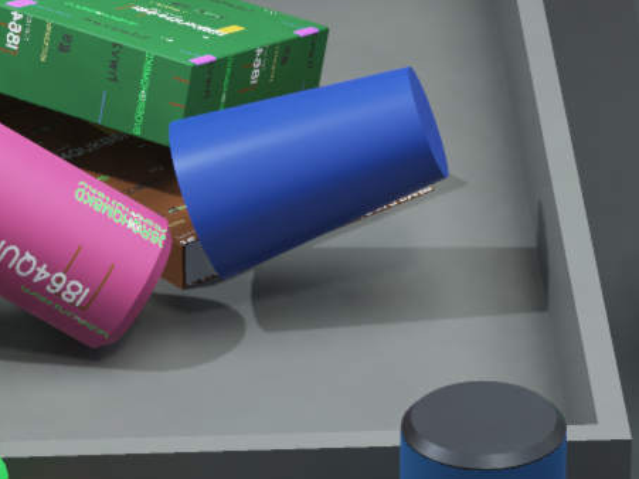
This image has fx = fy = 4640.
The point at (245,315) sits 217 cm from the camera.
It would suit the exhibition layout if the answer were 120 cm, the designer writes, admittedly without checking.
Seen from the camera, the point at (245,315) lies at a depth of 217 cm.
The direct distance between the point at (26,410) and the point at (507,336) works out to 23 cm.
